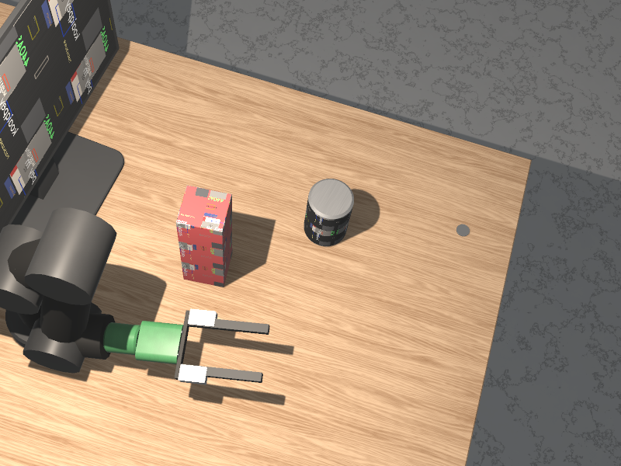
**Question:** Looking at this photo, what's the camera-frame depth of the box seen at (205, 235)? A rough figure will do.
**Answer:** 1.25 m

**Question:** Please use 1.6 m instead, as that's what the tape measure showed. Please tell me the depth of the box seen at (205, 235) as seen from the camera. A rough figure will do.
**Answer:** 1.6 m

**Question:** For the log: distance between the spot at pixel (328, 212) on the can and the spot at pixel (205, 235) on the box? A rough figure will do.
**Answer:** 0.28 m

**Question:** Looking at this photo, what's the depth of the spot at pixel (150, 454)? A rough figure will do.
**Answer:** 1.65 m

